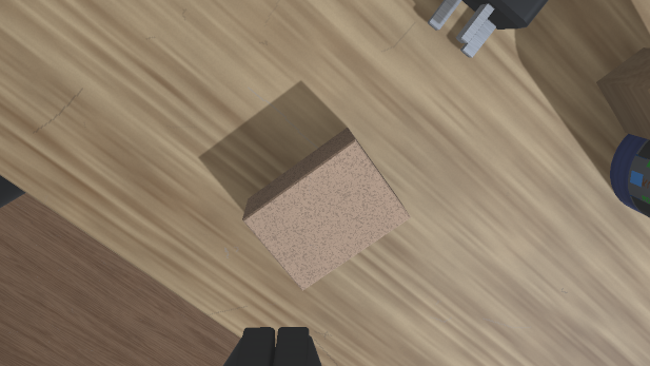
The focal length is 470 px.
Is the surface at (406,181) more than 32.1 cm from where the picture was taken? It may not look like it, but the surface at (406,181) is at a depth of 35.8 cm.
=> yes
